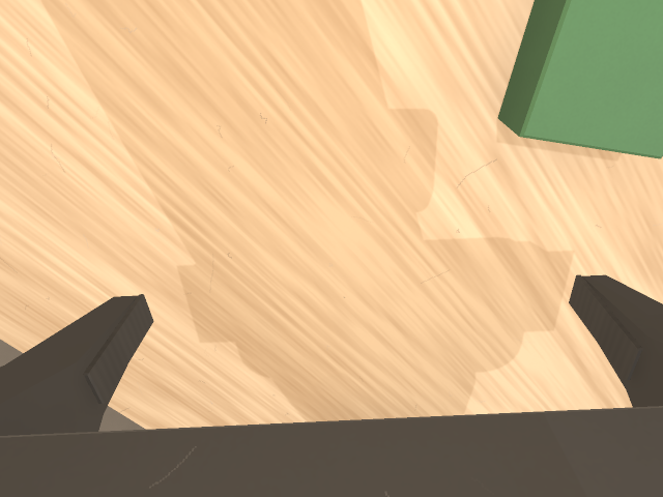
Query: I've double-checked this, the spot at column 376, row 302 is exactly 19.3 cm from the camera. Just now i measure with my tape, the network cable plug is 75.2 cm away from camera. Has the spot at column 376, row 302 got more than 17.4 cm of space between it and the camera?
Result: yes
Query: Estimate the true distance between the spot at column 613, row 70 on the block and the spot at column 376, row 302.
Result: about 12.4 cm
